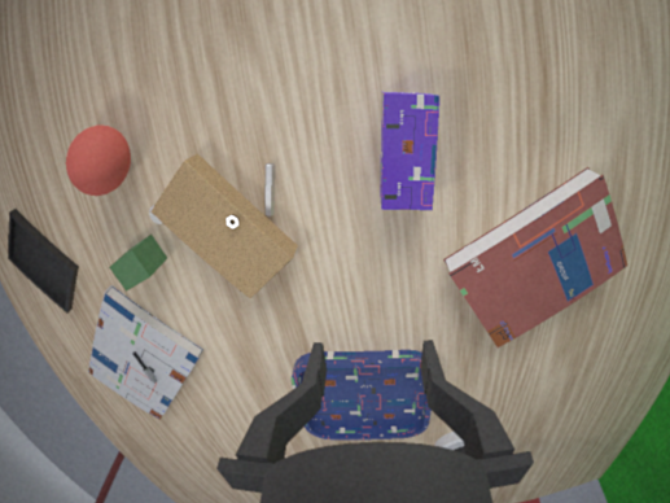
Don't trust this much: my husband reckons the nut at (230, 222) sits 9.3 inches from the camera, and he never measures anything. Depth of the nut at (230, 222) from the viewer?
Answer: 11.5 inches
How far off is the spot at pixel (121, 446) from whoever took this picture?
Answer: 23.8 inches
